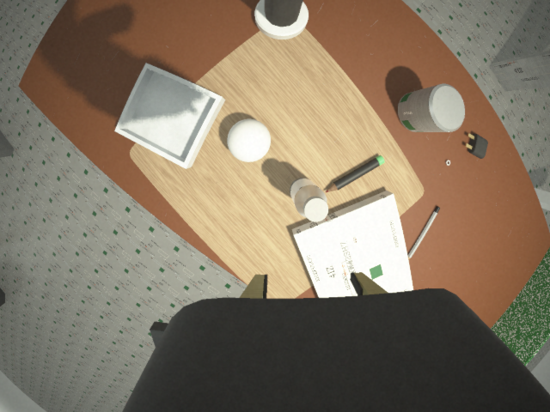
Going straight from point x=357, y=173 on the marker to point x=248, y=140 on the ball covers 19.2cm.
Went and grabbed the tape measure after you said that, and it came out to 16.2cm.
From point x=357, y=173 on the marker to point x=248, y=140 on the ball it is 16.2cm.
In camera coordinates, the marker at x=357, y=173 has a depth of 36.2cm.
